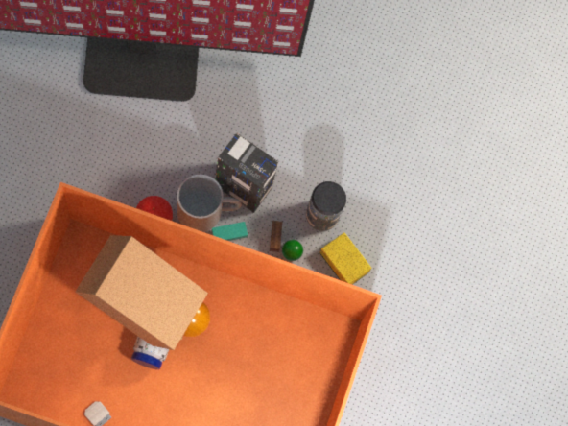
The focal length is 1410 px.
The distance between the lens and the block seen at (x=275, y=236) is 8.8 ft.
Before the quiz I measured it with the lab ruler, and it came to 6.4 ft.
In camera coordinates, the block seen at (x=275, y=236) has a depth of 6.4 ft.
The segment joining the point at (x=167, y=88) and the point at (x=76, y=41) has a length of 0.5 ft.
